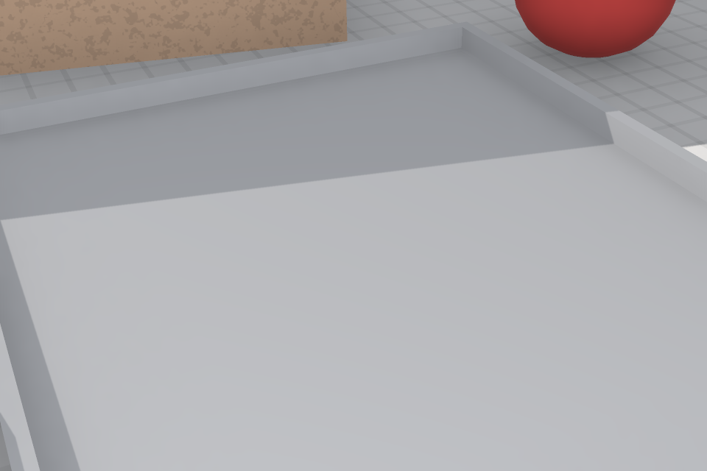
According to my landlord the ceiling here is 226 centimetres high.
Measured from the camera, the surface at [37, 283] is 25 centimetres away.
